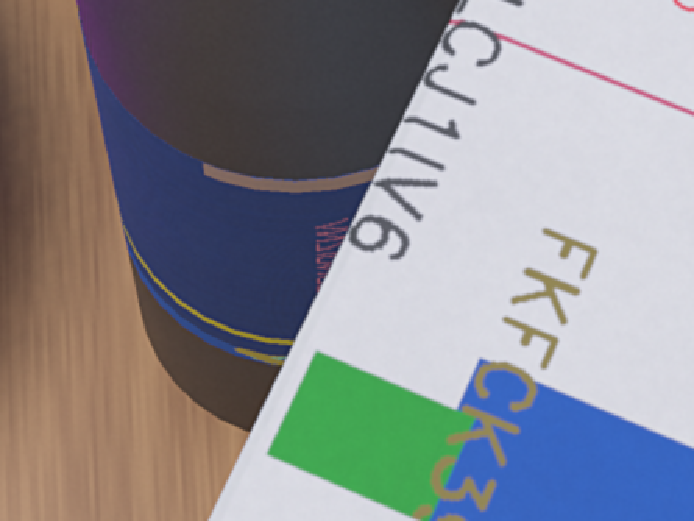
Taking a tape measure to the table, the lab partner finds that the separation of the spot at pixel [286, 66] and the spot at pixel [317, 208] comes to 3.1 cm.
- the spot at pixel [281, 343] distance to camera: 30.5 cm
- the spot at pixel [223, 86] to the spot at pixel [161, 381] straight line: 11.1 cm
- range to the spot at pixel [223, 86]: 24 cm
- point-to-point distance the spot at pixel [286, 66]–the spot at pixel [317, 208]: 3.1 cm
